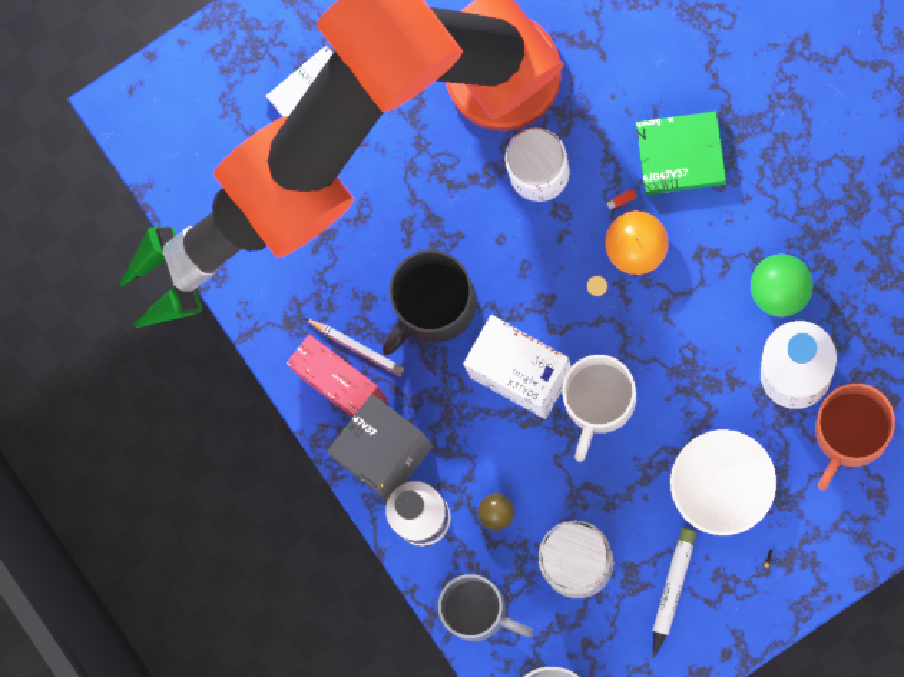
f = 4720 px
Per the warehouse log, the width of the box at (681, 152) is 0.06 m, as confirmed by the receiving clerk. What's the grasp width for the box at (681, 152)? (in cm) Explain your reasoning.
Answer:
Actual size = 6.0 cm (from the question)
No estimate is needed, so the answer is 6.0 cm.
